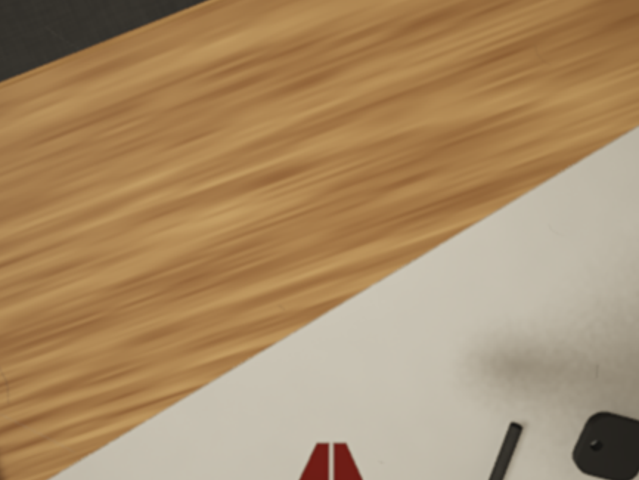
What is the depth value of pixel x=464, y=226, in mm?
171 millimetres

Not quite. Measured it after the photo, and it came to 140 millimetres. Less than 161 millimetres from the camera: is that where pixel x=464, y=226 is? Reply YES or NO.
YES

